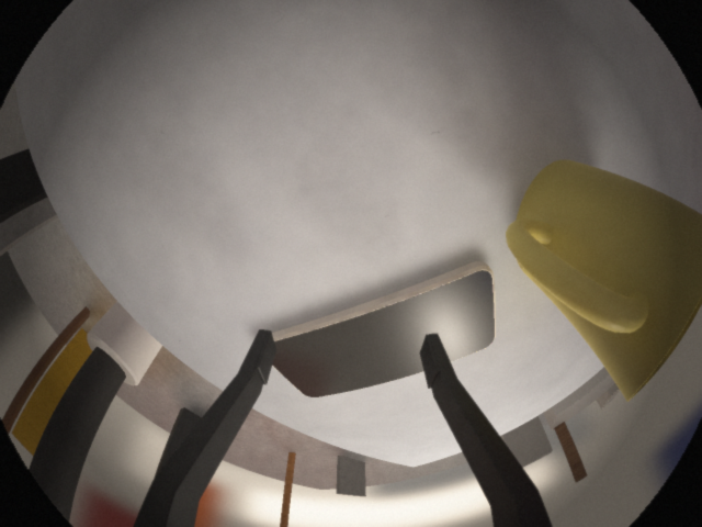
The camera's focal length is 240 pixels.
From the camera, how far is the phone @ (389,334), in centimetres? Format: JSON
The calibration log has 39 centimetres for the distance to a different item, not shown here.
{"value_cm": 13.2}
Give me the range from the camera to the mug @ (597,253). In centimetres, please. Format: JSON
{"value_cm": 5.4}
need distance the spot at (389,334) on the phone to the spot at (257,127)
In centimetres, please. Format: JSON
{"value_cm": 12.7}
